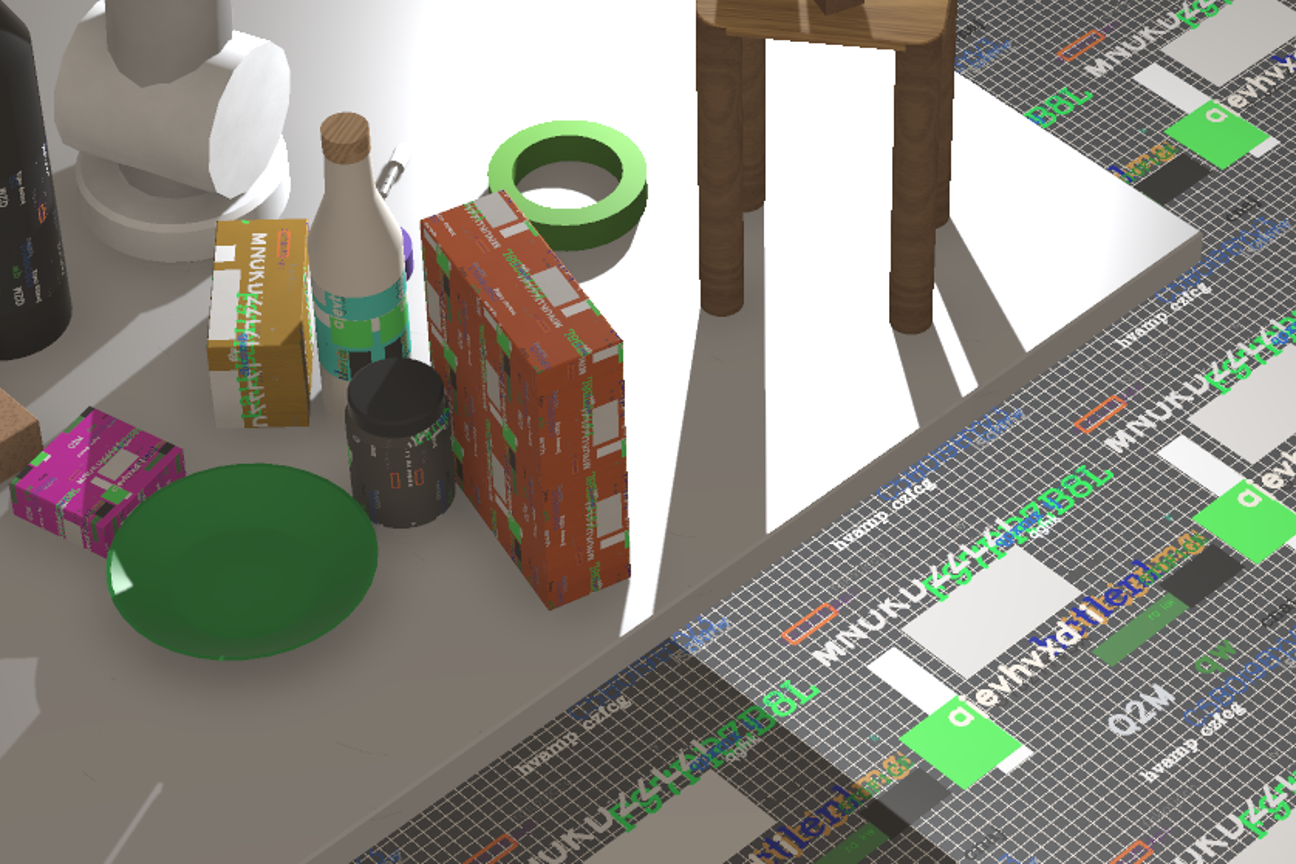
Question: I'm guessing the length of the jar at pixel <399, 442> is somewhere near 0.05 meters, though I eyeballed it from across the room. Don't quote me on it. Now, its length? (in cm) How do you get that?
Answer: Depth: about 268.2 cm
Endpoints: (393, 357), (405, 527)
Size in pixels = sqrt((405 - 393)^2 + (527 - 357)^2) = 170 px
Focal length: about 4280 px
Physical size = depth * size in pixels / focal length = 268.2 * 170 / 4280 = 10.7 cm
